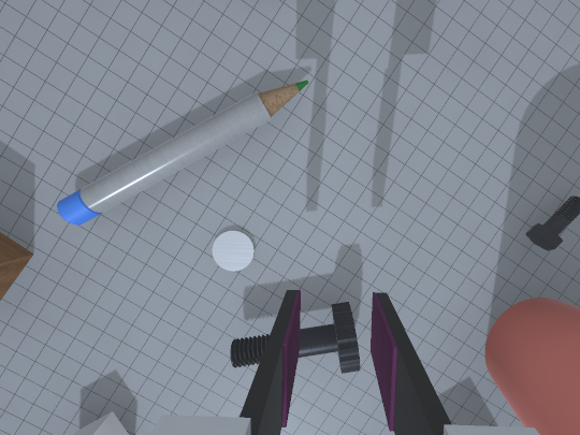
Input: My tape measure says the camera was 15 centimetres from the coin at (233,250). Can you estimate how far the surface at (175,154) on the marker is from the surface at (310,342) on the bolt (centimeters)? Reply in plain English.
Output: 10.2 centimetres
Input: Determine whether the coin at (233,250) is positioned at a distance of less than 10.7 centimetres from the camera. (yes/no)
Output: no
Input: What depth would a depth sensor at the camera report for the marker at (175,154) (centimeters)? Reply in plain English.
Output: 13.4 centimetres from the camera.
